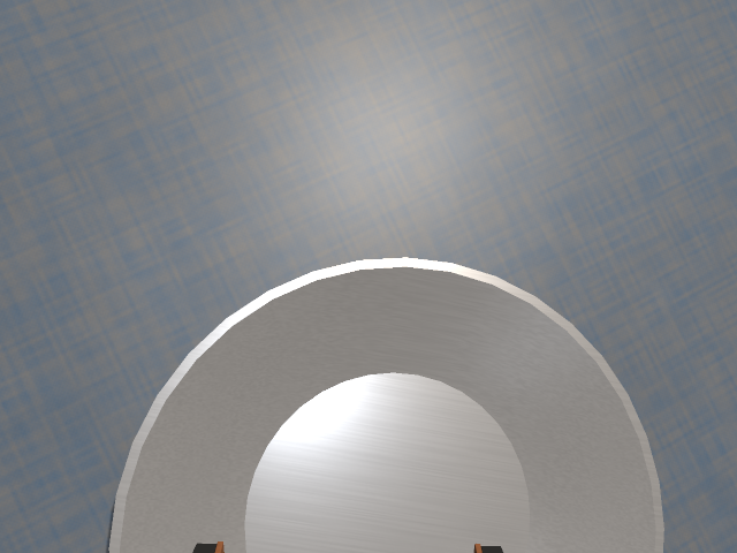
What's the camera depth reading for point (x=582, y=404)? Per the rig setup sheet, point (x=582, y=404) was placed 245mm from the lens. Based on your figure, 245mm.
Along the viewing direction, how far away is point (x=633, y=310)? 273mm.
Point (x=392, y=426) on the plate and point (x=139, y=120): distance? I get 151mm.
